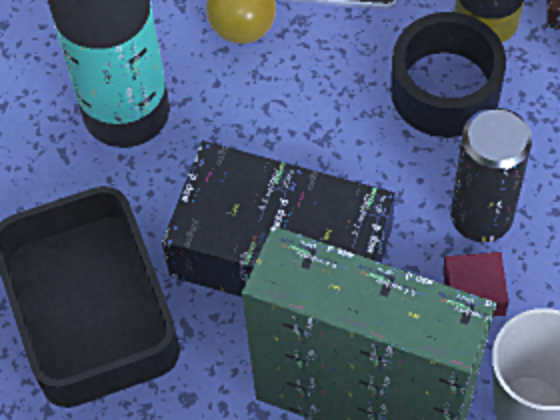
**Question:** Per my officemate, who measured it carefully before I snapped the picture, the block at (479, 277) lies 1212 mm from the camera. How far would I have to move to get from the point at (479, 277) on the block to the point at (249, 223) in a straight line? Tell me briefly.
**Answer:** 195 mm

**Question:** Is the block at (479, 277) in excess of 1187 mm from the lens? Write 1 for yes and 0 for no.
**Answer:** 1

